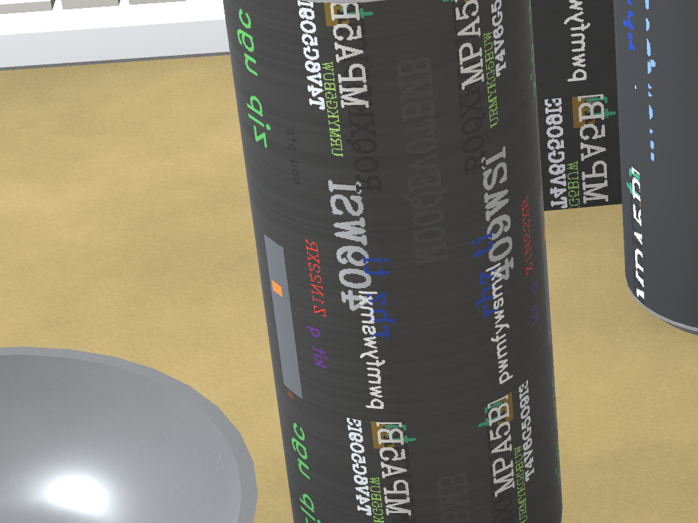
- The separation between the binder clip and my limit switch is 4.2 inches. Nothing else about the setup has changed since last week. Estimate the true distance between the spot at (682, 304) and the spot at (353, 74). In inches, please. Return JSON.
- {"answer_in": 5.9}
